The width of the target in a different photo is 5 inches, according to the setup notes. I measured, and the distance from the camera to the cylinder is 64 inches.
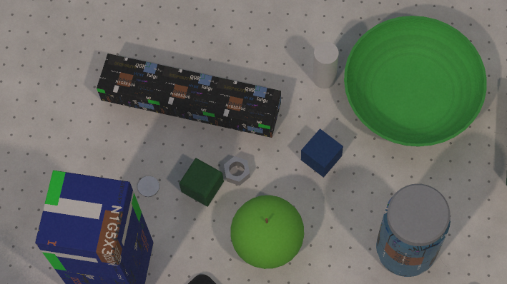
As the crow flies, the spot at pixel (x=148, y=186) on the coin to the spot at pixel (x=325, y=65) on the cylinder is 11.9 inches.
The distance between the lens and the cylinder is 64 inches.
